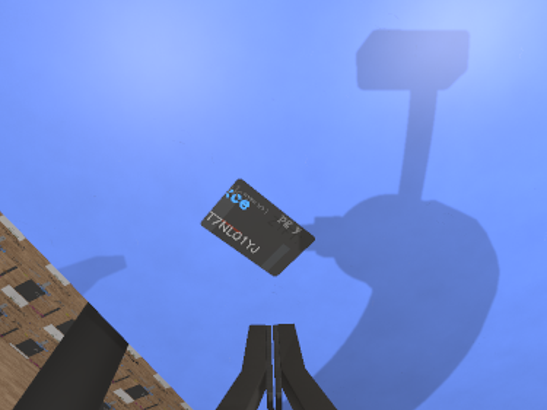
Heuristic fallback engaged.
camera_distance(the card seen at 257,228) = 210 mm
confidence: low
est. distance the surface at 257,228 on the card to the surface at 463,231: 179 mm
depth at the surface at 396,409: 382 mm
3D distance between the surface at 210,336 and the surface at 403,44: 300 mm
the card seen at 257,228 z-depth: 278 mm
